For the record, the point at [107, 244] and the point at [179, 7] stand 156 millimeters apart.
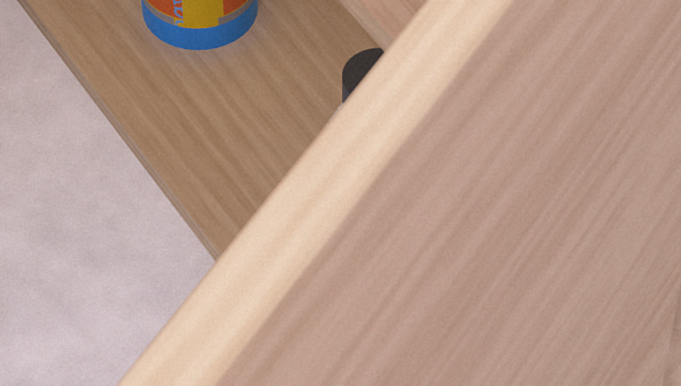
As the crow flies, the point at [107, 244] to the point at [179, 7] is 156 millimeters.
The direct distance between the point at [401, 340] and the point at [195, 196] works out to 802 millimeters.
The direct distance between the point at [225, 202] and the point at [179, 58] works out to 119 millimeters.
